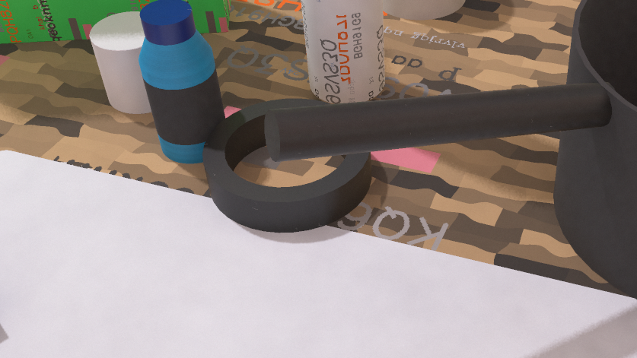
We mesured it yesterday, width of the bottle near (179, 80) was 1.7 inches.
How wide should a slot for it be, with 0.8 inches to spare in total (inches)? 2.5
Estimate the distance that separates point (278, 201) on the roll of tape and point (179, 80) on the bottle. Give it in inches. 3.8
